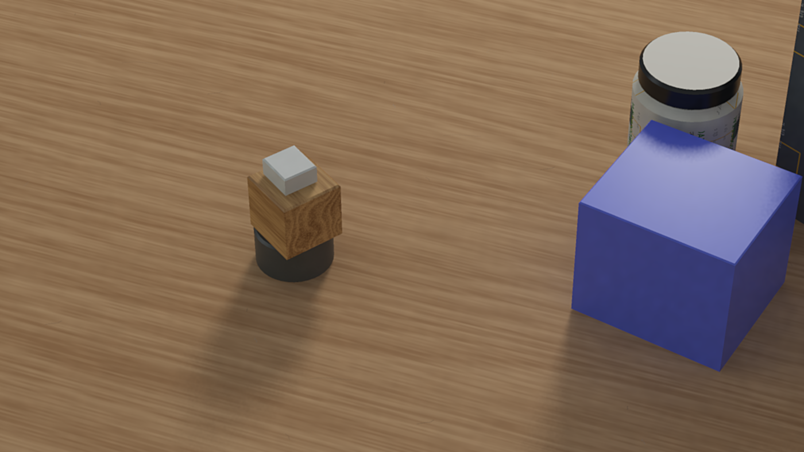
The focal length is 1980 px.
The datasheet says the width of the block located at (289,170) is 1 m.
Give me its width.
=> I think there's been a mix-up: it looks like 1 in, not 1 m.
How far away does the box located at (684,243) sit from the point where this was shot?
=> 41.8 in.
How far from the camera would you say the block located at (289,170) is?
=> 44 in.
